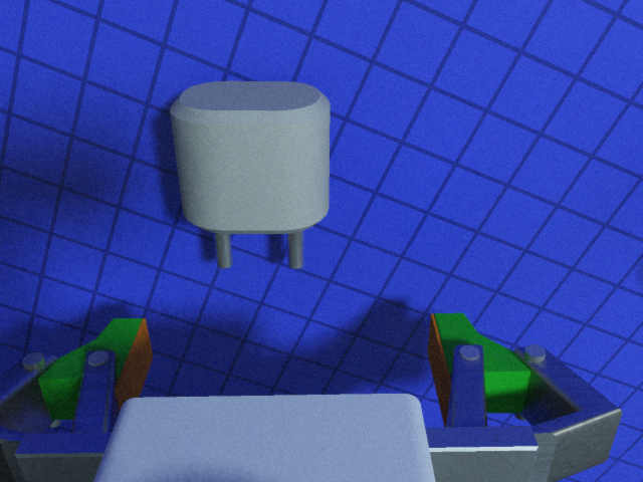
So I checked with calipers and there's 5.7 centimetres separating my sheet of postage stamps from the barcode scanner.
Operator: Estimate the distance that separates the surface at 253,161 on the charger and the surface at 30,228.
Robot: 7.9 centimetres.
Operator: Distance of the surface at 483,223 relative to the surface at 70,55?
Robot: 11.6 centimetres.
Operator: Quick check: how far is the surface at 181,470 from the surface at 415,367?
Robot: 11.9 centimetres.
